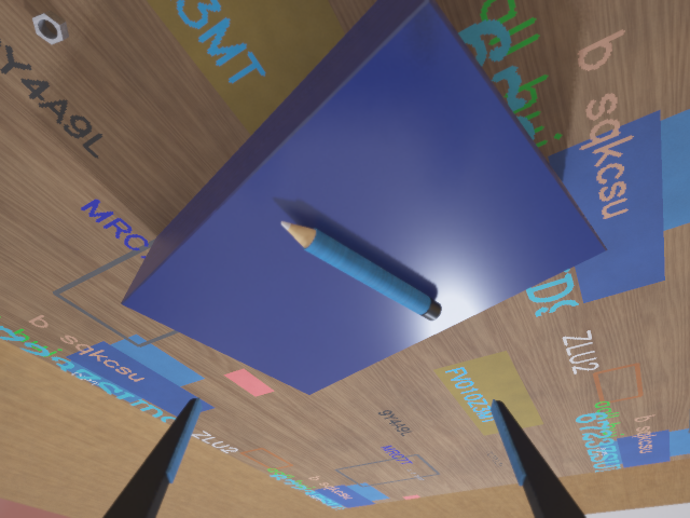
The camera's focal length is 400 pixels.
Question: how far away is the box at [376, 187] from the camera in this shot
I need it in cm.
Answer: The box at [376, 187] sits about 14.9cm away.

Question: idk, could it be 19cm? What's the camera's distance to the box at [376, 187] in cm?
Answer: The camera is 14.9cm from the box at [376, 187].

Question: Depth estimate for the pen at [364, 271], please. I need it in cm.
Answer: I'd estimate 16.7cm.

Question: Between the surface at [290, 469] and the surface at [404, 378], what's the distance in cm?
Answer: Approximately 25.5cm.

